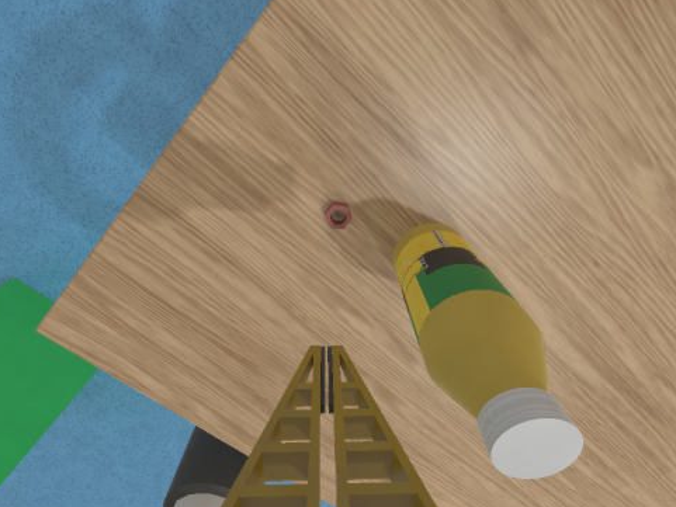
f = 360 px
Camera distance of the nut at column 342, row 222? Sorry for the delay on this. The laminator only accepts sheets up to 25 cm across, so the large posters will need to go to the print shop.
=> Around 24 cm.
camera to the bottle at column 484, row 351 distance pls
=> It's 14 cm away.
